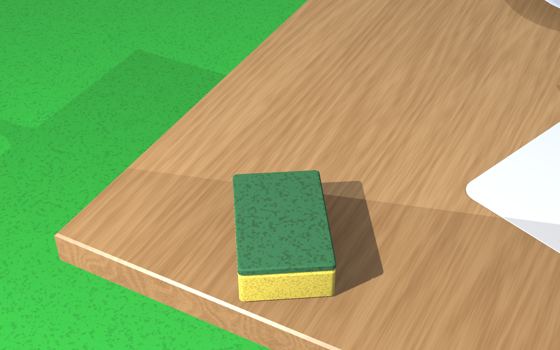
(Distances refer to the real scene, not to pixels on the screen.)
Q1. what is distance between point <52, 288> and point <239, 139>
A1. Close to 111.4 centimeters.

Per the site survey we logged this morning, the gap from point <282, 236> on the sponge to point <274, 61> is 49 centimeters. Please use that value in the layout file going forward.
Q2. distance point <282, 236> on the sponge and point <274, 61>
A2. Based on your figure, 49 centimeters.

